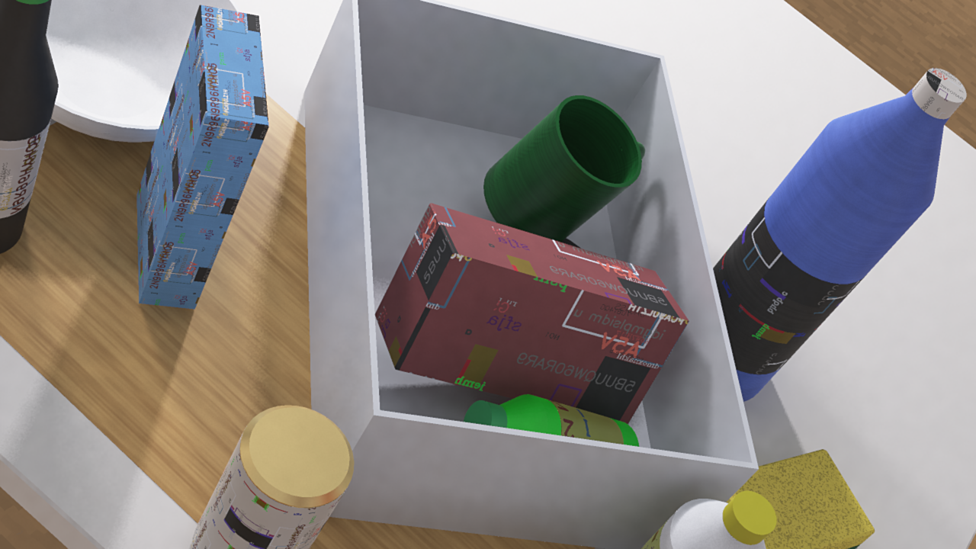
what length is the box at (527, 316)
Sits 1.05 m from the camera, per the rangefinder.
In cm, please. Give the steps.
Distance from the camera = 105.0 cm, as given
Edge pixels: (392, 279), (664, 362)
Apparent size = √((664 - 392)² + (362 - 279)²) = 284 px
Focal length ≈ 1530 px
Actual size = distance from the camera × apparent size / focal length = 105.0 × 284 / 1530 = 19.5 cm
